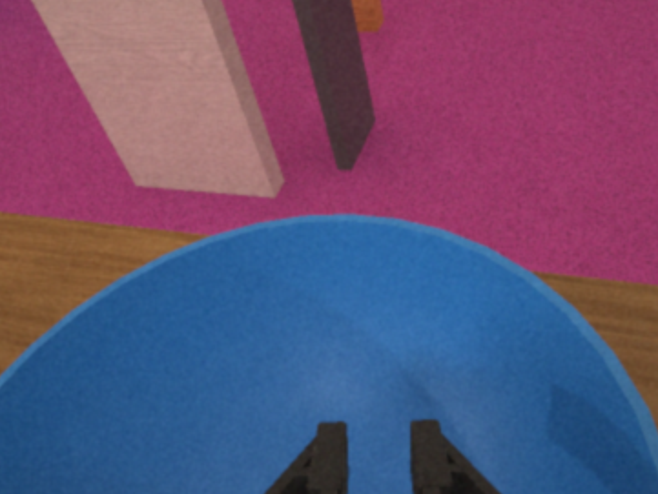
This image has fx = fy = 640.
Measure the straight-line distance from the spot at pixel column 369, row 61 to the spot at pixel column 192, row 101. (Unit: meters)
0.683
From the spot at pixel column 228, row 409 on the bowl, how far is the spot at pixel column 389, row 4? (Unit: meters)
2.064
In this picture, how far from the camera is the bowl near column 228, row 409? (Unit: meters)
0.219
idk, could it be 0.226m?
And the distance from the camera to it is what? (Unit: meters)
0.219
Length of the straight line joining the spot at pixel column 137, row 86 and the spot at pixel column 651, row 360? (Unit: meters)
1.337
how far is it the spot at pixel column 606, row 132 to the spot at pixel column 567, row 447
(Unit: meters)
1.418
